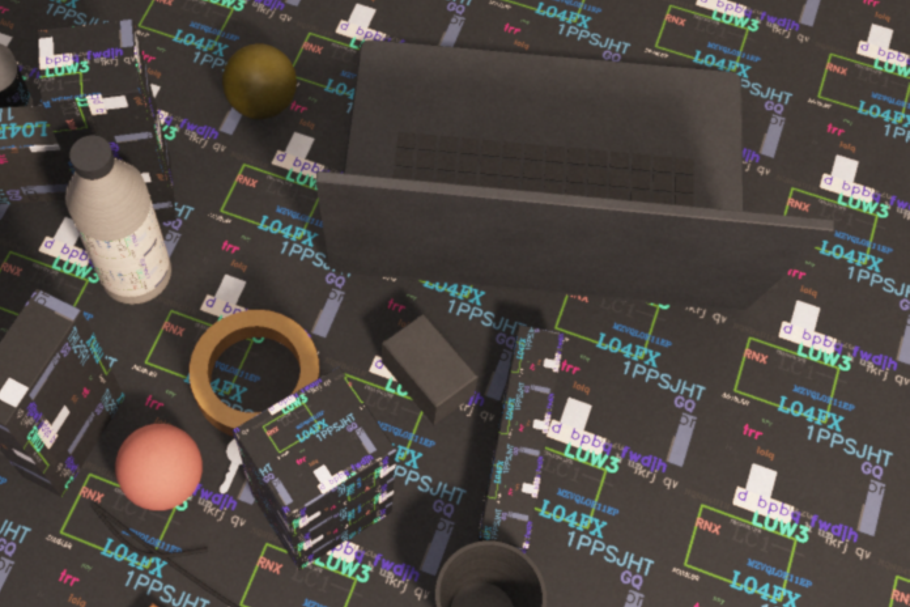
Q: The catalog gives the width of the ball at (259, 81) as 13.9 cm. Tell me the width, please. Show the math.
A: Actual size = 13.9 cm (as stated)
There's nothing to calculate: the width is 13.9 cm.
